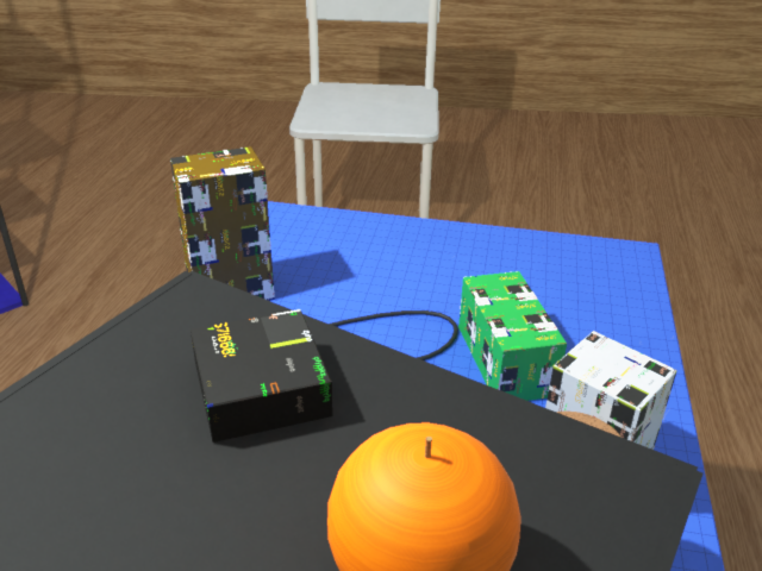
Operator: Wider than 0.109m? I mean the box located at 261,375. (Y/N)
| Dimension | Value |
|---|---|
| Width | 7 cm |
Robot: N
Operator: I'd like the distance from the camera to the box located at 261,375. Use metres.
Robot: 0.438m
